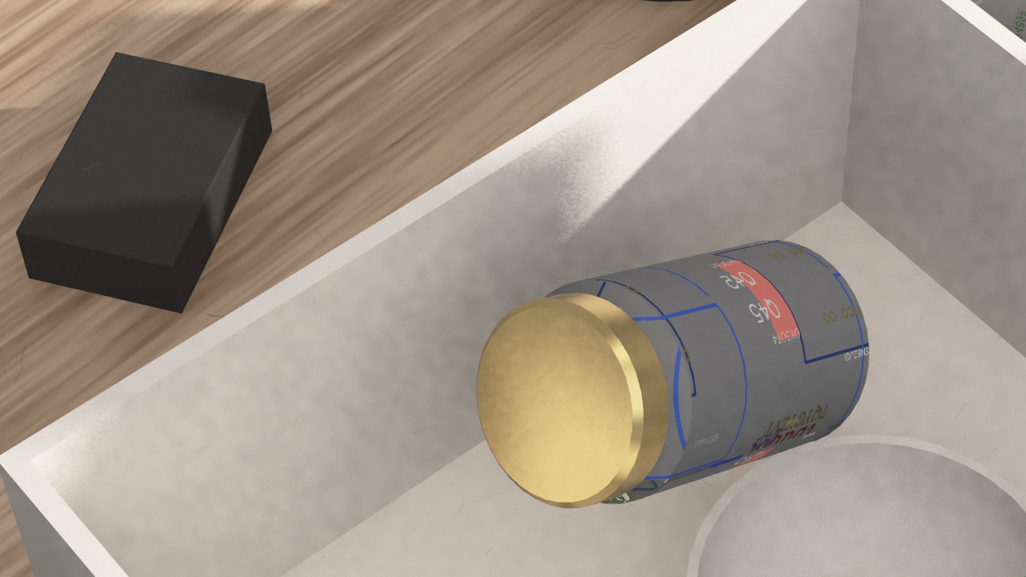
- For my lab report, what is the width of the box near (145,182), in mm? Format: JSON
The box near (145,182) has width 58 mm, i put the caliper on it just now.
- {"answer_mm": 58}
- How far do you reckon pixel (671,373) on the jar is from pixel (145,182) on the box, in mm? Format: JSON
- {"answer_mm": 234}
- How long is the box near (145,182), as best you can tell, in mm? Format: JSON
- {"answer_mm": 85}
